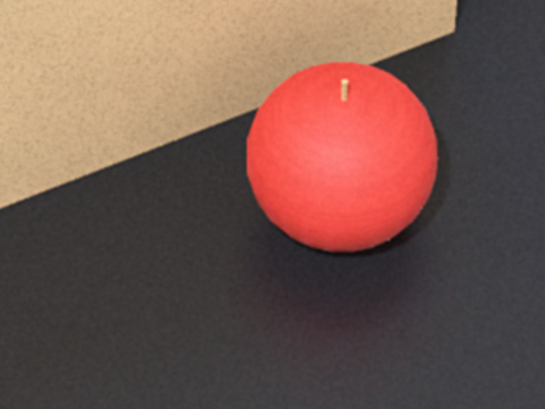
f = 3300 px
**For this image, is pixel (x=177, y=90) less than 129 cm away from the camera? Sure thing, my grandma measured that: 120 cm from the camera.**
yes

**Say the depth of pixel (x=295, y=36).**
The depth is 121 cm.

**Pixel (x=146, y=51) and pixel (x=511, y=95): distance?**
Straight line: 15 cm.

